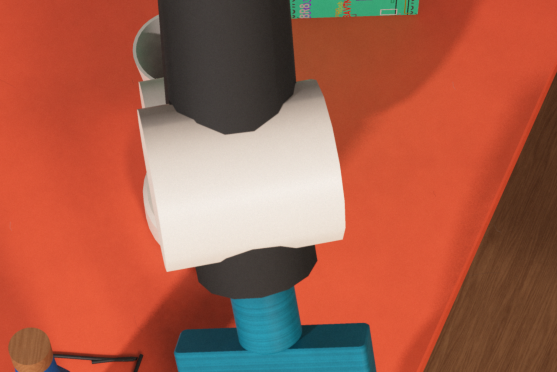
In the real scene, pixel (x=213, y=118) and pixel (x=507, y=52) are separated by 25.3 inches, point to point.
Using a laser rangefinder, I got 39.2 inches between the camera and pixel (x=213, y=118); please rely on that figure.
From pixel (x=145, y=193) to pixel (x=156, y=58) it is 5.8 inches.
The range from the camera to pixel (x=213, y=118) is 39.2 inches.
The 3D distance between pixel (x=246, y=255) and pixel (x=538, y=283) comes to 47.7 inches.
